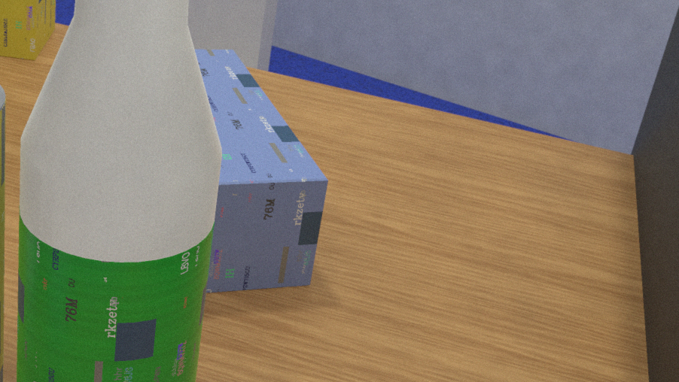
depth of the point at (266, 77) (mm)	731
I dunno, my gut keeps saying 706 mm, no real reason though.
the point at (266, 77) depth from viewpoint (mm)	731
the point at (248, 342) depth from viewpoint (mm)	456
